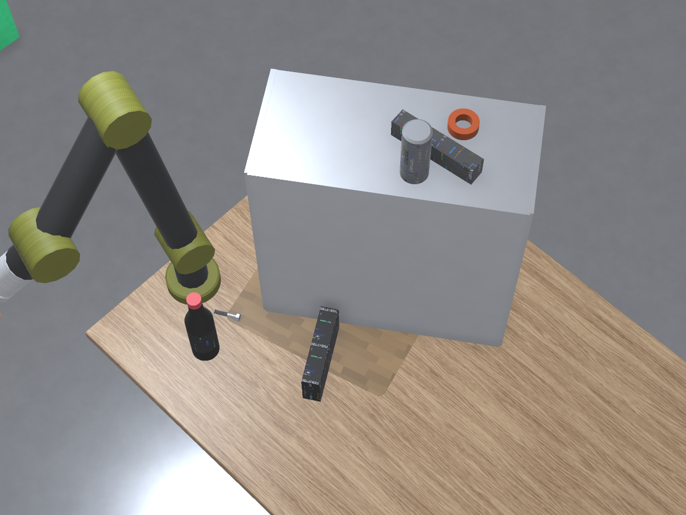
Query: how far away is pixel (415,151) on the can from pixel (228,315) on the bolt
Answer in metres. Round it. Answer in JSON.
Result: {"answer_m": 0.7}
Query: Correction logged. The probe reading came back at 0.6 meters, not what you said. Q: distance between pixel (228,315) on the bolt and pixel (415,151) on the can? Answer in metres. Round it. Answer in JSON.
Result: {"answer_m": 0.6}
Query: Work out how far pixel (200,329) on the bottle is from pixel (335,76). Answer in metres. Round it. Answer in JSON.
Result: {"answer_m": 1.4}
